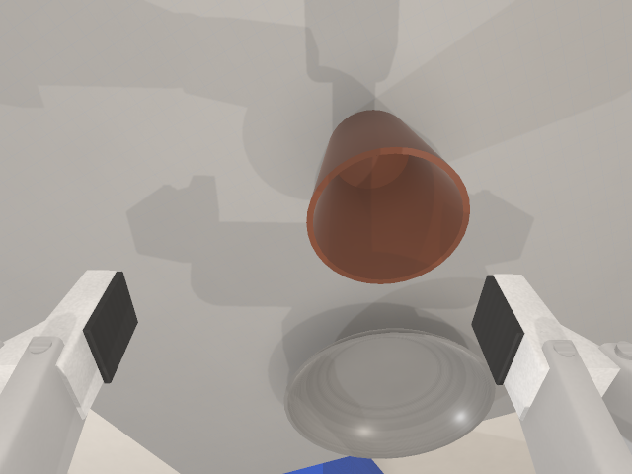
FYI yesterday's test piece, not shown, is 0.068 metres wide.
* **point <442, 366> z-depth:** 0.37 metres
